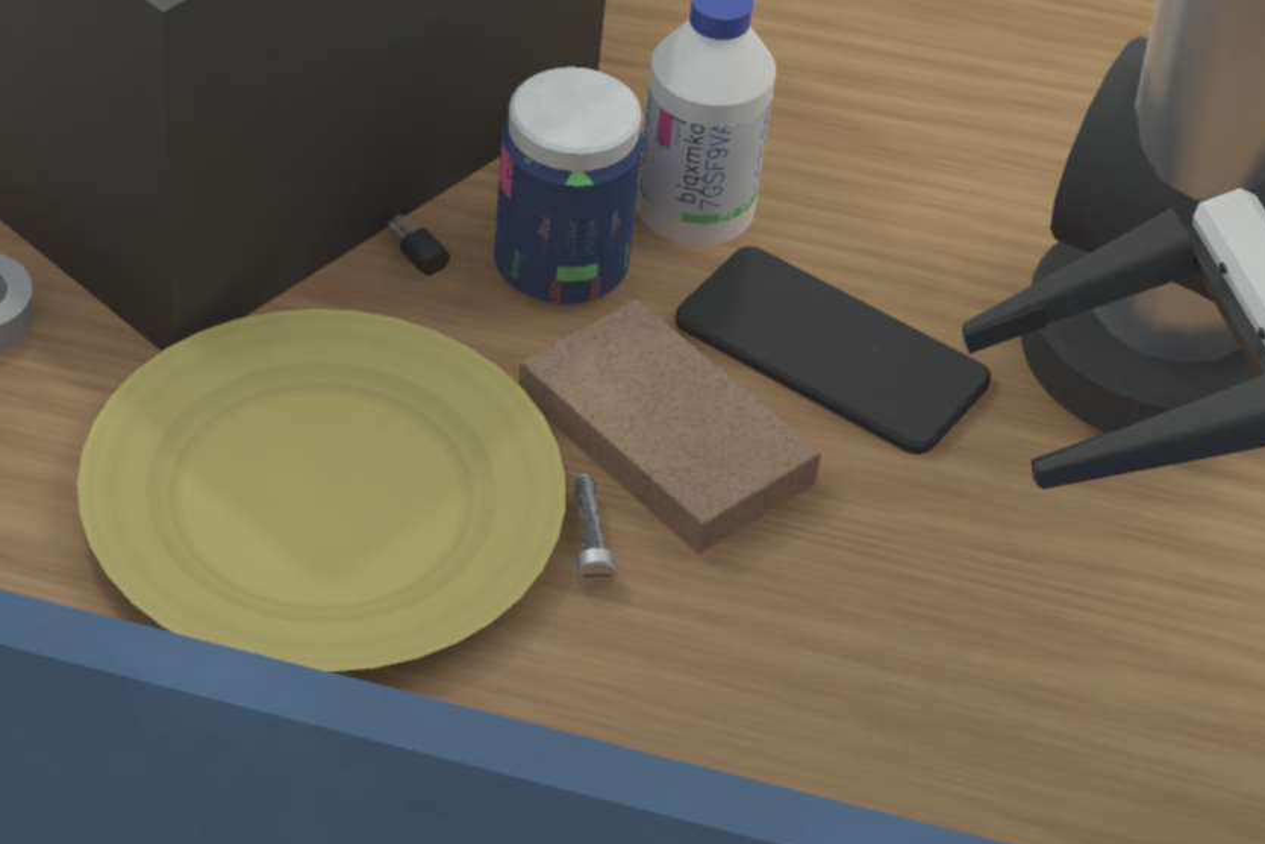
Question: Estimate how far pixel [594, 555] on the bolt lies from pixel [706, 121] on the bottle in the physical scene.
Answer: roughly 0.24 meters

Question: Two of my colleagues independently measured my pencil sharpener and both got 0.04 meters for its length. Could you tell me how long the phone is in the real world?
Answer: I make the phone about 0.14 meters.

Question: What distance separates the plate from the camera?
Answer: The camera is 1.43 meters from the plate.

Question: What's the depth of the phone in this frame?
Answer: Roughly 1.48 meters from the viewpoint.

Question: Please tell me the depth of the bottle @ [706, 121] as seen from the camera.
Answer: The camera is 1.49 meters from the bottle @ [706, 121].

